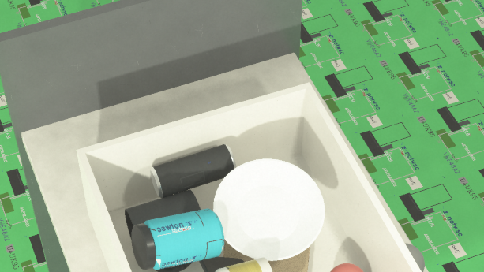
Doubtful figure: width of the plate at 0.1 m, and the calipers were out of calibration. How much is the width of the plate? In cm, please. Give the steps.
Distance ~ 170.9 cm
Opposite edges: (223, 228), (319, 189)
Apparent size = sqrt((319 - 223)**2 + (228 - 189)**2) = 104 px
Focal length ~ 1110 px
Physical size = distance * apparent size / focal length = 170.9 * 104 / 1110 = 16.0 cm
